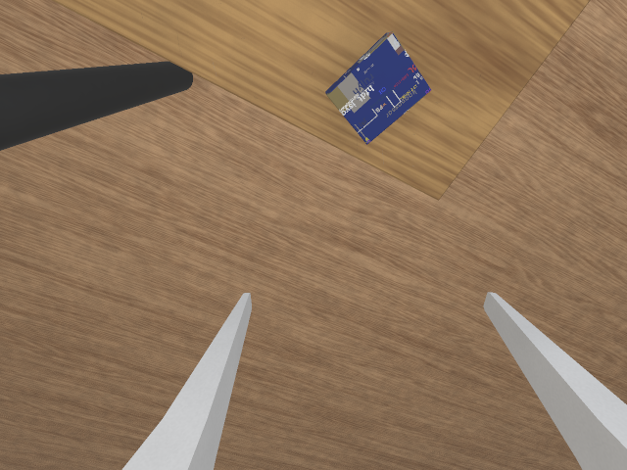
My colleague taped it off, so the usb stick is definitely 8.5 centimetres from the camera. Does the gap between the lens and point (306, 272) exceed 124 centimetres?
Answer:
Yes.
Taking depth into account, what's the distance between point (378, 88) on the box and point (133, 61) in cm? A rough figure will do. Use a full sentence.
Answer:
The distance from point (378, 88) on the box to point (133, 61) is 106 centimetres.
